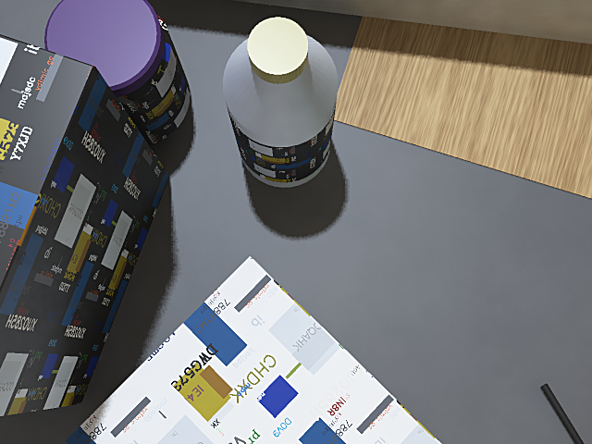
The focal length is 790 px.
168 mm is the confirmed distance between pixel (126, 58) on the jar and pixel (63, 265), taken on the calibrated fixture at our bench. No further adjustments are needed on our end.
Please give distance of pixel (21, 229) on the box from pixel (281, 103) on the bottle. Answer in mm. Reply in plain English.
Straight line: 194 mm.
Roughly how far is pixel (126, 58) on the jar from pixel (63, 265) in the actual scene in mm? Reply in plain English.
168 mm
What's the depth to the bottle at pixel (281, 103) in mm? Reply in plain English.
543 mm.
